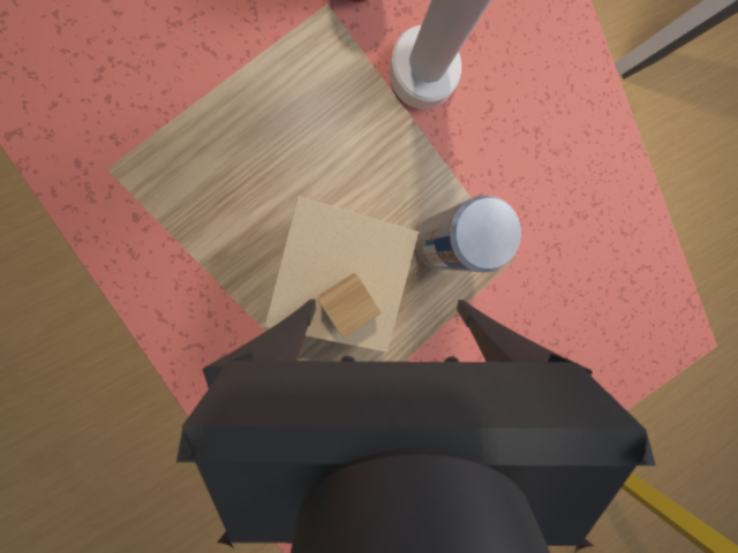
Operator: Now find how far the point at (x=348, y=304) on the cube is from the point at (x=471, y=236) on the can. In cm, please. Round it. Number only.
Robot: 13
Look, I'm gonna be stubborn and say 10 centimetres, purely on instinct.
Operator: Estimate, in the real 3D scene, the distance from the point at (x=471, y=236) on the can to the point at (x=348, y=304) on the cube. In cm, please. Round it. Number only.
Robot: 13
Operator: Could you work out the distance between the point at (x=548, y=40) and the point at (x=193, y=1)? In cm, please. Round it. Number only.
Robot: 46
